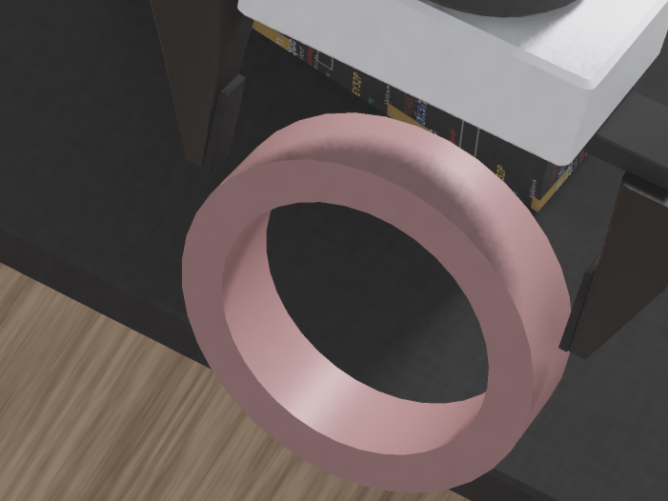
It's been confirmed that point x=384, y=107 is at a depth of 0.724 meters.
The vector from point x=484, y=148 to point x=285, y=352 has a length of 0.19 meters.
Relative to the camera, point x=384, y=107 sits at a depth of 0.724 meters.
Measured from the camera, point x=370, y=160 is 0.482 meters away.
